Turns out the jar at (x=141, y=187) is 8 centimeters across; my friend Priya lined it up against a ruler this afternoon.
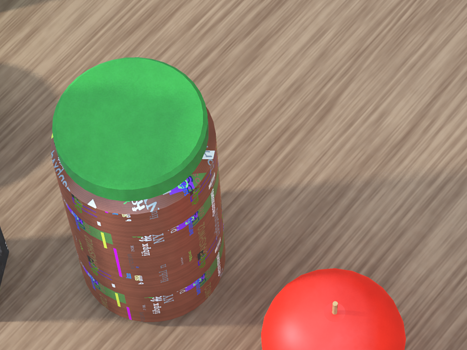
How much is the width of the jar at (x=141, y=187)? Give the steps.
Real size = 8.0 cm, as given
No estimate is needed, so the answer is 8.0 cm.
